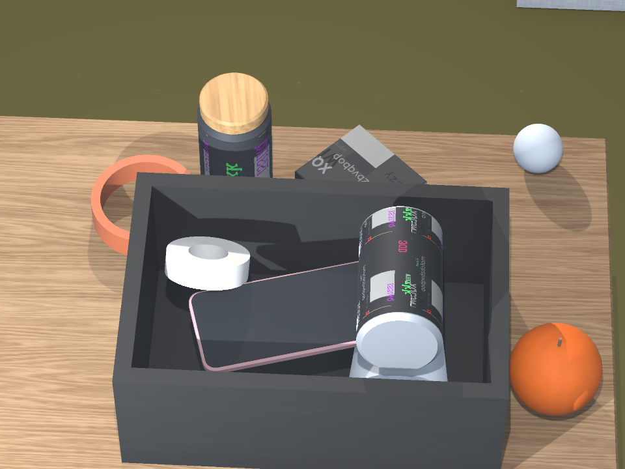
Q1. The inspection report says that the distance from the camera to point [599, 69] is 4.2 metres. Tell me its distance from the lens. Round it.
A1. 4.2 metres

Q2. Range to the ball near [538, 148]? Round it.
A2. 2.6 metres

